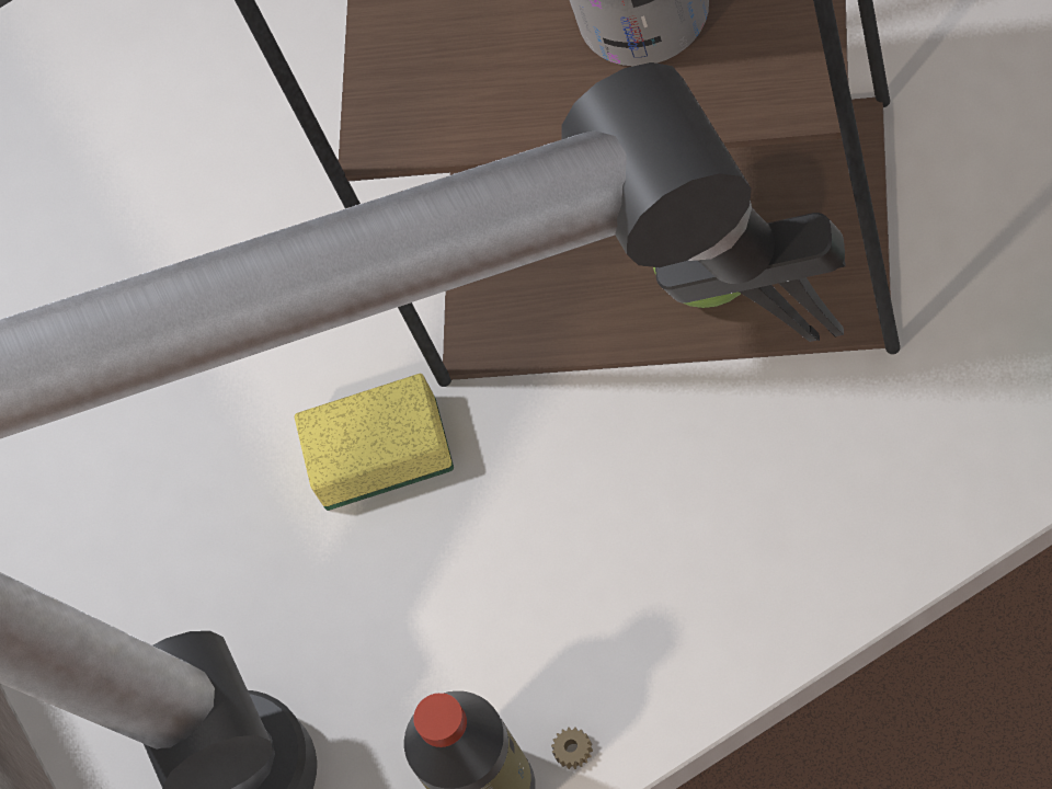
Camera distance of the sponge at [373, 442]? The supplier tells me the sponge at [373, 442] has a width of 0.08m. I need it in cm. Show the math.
Real span ~ 8.0 cm, as given
Edges: (305, 463), (441, 420)
Apparent span = sqrt((441 - 305)**2 + (463 - 420)**2) = 143 px
Focal length ~ 2850 px
Distance = focal length * real span / apparent span = 2850 * 8.0 / 143 = 159.4 cm
